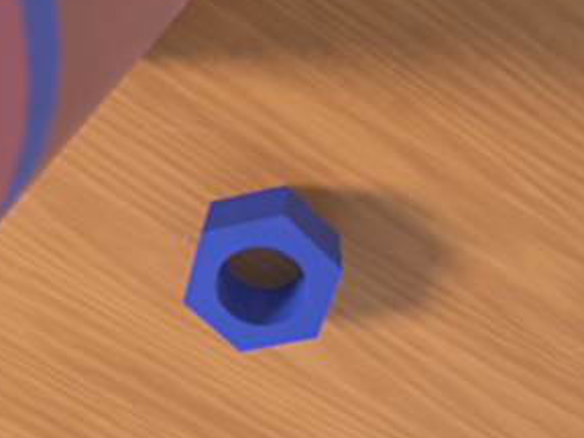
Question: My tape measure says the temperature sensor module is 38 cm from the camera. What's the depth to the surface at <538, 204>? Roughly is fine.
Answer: approximately 18 cm

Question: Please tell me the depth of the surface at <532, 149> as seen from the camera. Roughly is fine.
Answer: approximately 17 cm

